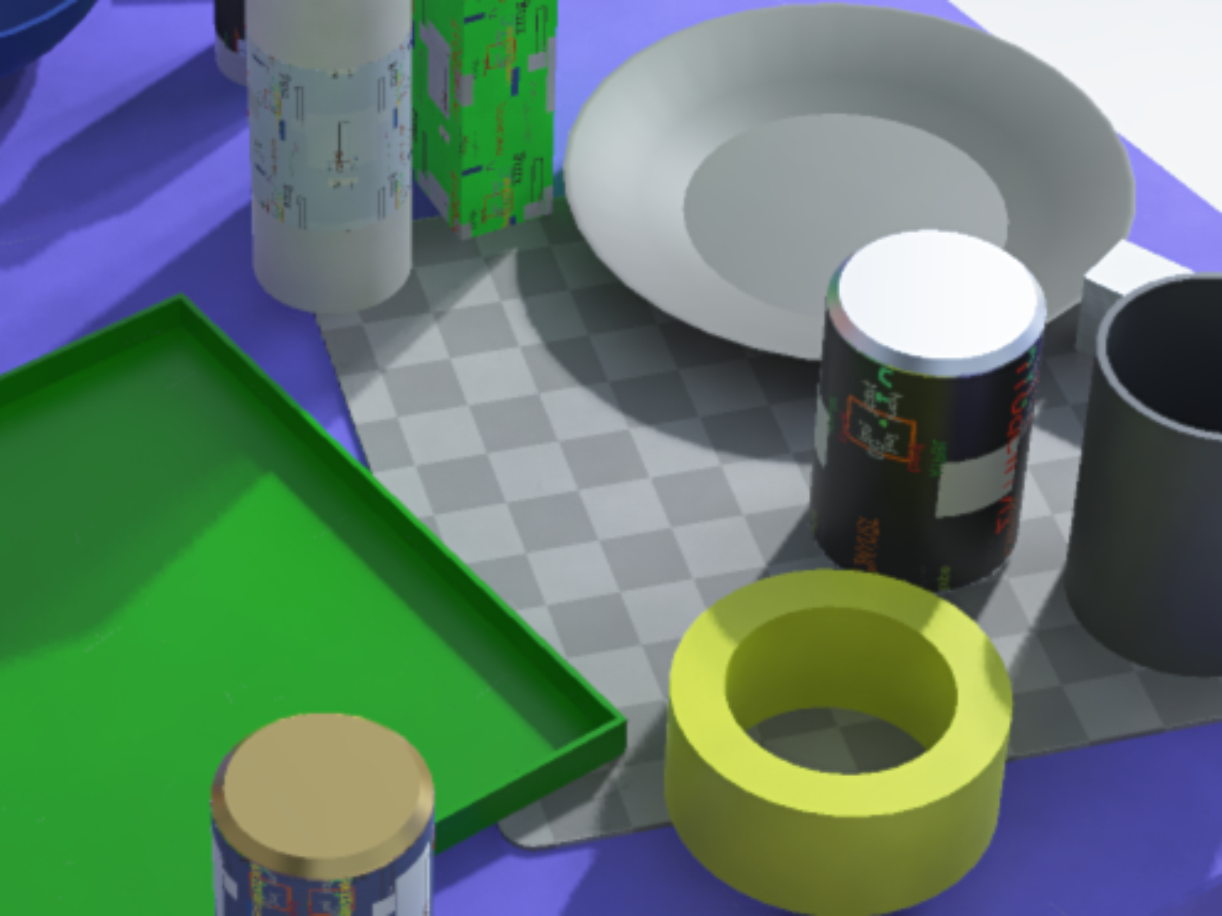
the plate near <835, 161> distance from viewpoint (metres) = 1.67
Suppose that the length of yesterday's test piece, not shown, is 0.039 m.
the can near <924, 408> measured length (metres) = 0.12
